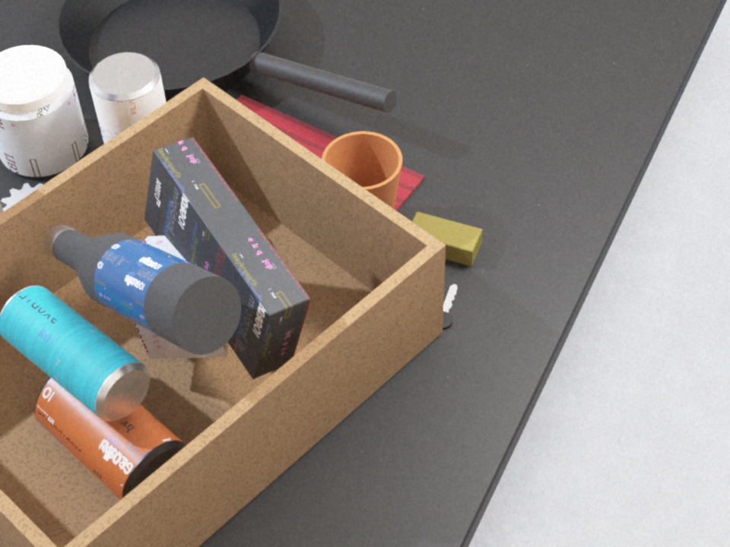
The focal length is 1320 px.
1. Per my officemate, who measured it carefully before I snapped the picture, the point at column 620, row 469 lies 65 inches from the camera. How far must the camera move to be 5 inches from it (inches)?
60
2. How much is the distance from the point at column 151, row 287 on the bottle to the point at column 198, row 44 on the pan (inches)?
19
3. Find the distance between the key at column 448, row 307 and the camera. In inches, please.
43.2
